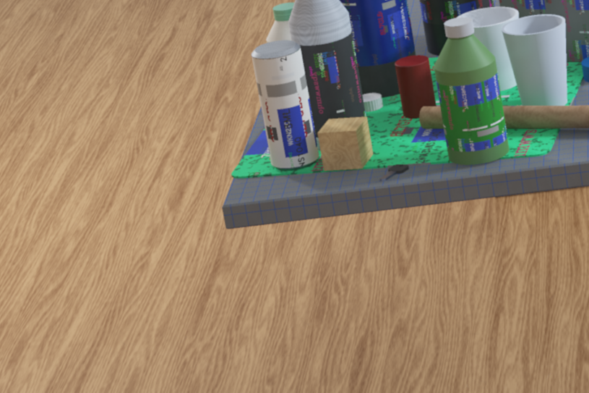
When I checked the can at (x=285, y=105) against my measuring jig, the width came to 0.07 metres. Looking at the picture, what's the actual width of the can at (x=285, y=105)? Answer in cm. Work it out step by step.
Actual span = 7.0 cm (as stated)
So the width is 7.0 cm.
